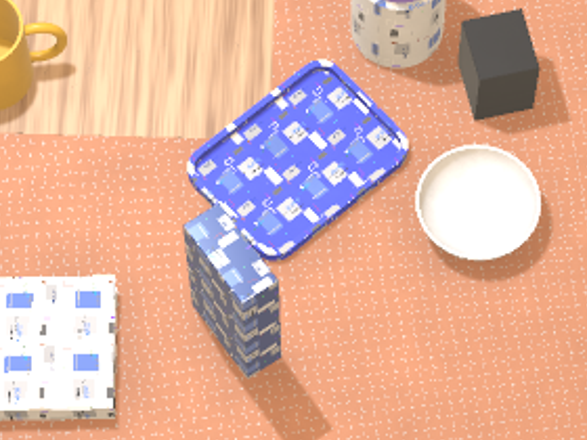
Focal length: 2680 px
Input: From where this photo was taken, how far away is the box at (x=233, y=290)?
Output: 2.23 m
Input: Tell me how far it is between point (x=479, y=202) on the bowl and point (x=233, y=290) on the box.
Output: 0.32 m
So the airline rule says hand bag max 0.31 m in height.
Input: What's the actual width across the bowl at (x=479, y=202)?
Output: 0.11 m
